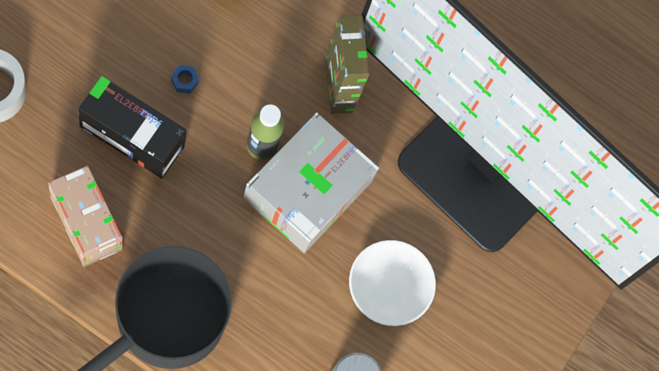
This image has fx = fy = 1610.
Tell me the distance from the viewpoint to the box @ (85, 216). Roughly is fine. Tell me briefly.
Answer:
Somewhere near 2.4 m.
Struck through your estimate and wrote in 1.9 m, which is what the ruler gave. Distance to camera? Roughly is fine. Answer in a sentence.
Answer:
You said it's 1.9 m.
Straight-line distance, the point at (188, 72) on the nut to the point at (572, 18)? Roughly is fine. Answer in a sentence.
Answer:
It comes to 0.5 m.
